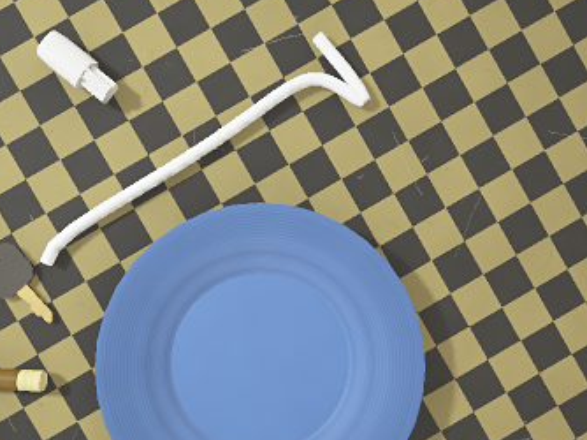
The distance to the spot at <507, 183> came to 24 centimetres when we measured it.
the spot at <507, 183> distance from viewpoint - 24 centimetres
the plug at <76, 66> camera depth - 21.2 centimetres
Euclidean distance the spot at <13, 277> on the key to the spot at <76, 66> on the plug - 9.2 centimetres
